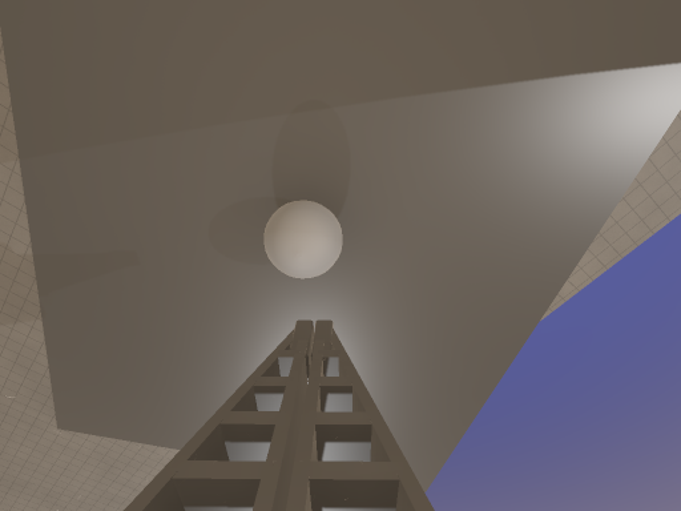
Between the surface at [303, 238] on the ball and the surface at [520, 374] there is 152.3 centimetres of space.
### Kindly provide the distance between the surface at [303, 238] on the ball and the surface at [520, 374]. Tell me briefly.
It's 152.3 centimetres.

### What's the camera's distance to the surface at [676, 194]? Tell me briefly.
The depth is 17.8 centimetres.

